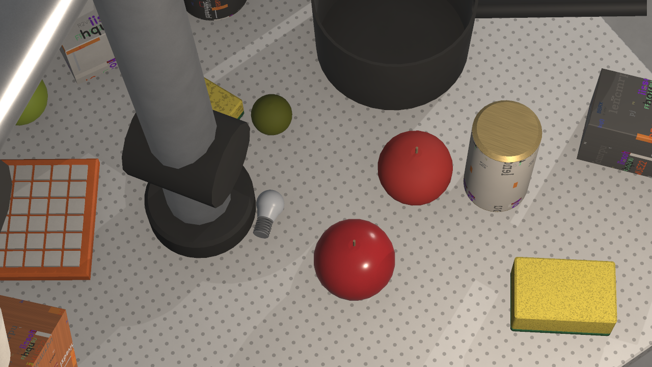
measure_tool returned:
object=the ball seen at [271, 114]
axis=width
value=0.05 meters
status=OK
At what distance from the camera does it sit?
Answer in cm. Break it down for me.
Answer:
Physical size = 5.0 cm (your figure)
Endpoints: (251, 114), (292, 114)
Apparent size = 292 − 251 = 41 px
Focal length ≈ 1330 px
Distance from the camera = focal length × physical size ÷ apparent size = 1330 × 5.0 ÷ 41 = 162.2 cm
